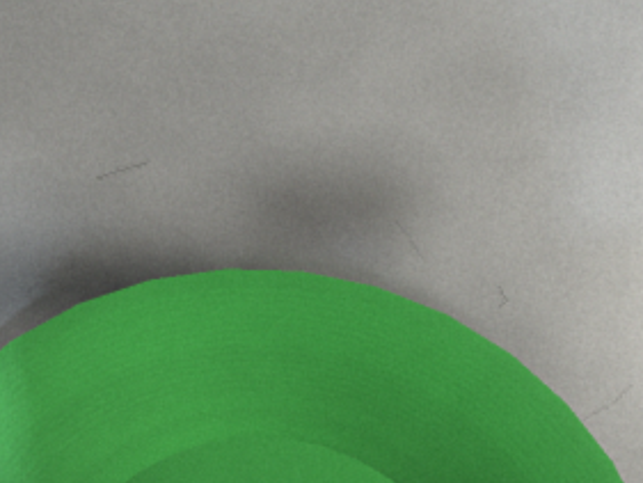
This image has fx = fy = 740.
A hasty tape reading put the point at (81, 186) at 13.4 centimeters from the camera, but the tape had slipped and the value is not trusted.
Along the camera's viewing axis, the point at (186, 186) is 14.1 centimeters out.
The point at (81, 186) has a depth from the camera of 14.1 centimeters.
